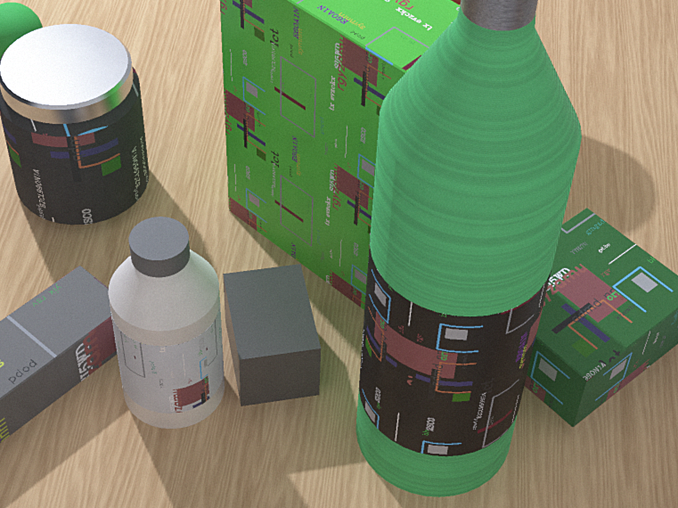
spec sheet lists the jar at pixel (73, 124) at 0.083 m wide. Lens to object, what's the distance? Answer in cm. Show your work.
Actual span ≈ 8.3 cm (from the question)
Edges: (4, 134), (143, 114)
Span in the image = √((143 - 4)² + (134 - 114)²) = 140 px
Focal length ≈ 1290 px
Depth = focal length · actual span / span in the image = 1290 · 8.3 / 140 = 76.5 cm
